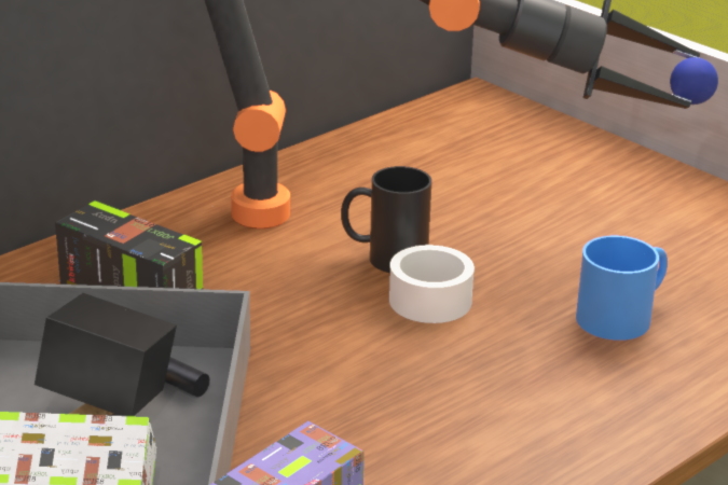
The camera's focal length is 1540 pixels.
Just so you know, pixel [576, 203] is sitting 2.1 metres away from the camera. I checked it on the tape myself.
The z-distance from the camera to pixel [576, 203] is 2.1 metres.
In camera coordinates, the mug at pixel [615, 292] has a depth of 1.8 metres.
